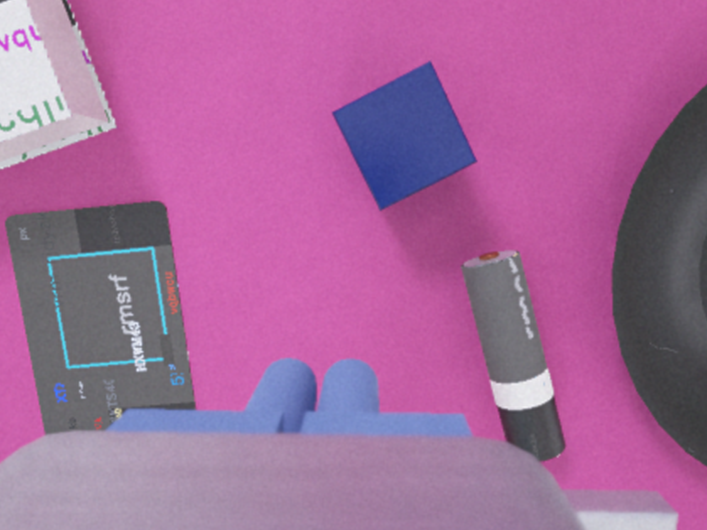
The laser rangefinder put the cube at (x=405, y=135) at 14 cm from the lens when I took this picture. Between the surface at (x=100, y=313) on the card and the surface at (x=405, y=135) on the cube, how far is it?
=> I get 11 cm.
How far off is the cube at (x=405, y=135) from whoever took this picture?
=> You said it's 14 cm.
